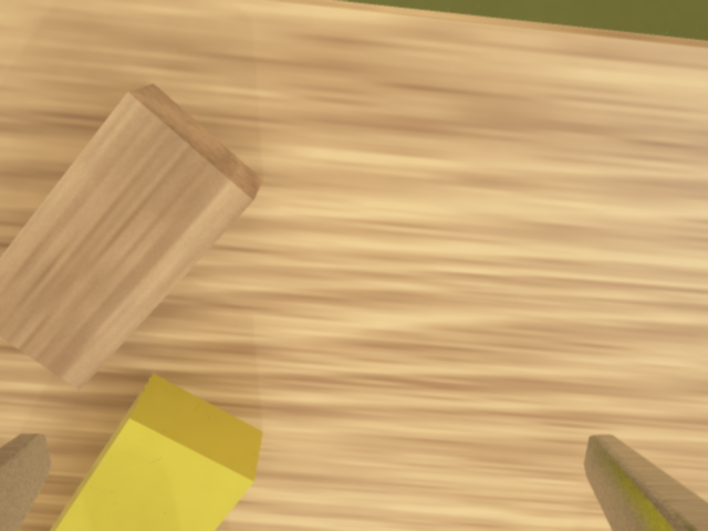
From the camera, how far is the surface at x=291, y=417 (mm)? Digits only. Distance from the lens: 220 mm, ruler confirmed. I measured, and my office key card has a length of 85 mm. 220
